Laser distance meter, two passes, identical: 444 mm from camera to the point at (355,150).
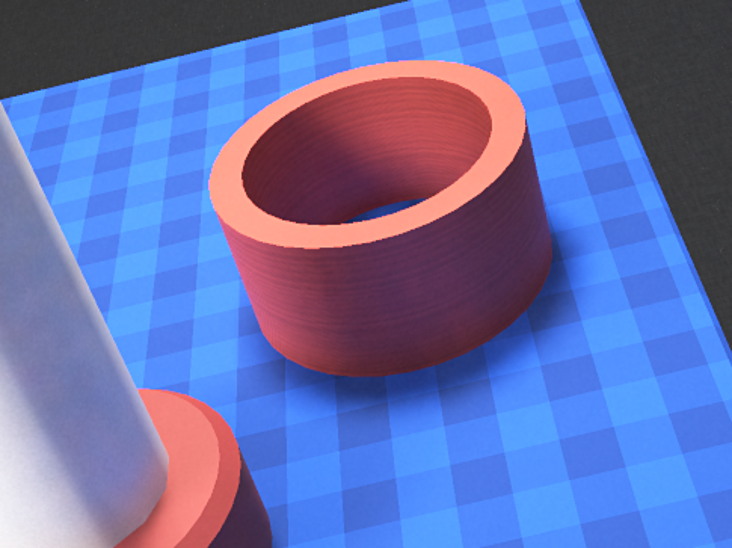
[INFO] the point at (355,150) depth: 444 mm
